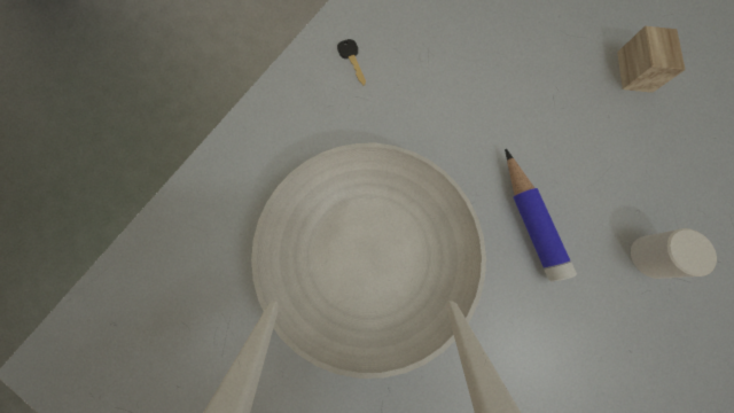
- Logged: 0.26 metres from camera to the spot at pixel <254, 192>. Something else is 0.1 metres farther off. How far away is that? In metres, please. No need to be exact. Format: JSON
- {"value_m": 0.36}
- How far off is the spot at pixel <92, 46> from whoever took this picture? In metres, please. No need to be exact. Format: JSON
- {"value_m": 1.39}
